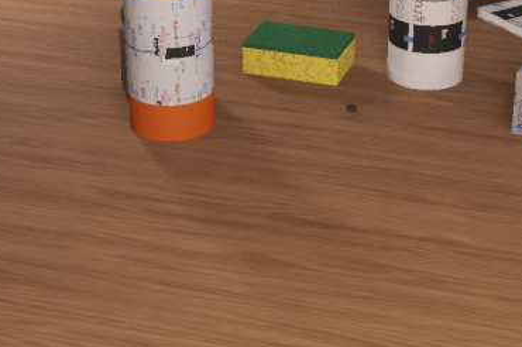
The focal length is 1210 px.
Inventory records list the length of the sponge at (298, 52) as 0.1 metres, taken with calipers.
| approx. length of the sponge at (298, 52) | 0.1 metres |
